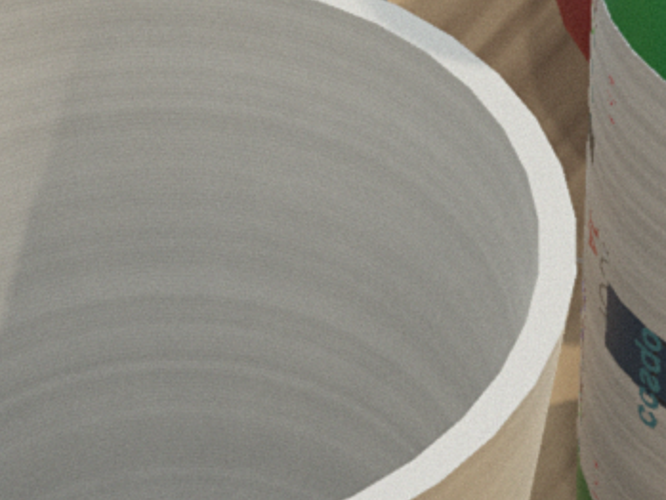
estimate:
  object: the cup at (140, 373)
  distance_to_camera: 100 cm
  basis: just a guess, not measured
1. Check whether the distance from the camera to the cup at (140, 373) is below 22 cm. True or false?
false
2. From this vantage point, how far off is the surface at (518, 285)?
30 cm
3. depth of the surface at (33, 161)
32 cm
